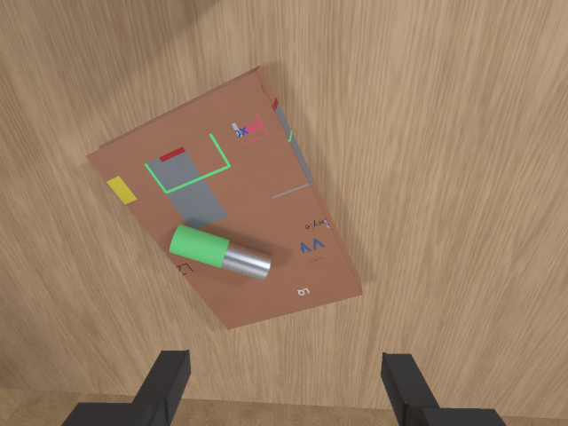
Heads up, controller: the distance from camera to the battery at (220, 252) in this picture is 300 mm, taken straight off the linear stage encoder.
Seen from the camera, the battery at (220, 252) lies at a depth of 300 mm.
